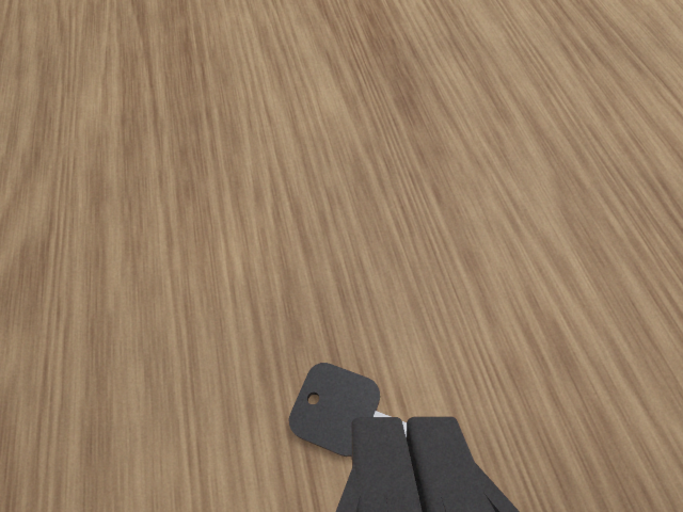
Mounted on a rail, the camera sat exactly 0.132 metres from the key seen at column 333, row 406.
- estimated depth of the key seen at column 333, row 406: 0.132 metres
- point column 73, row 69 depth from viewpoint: 0.214 metres
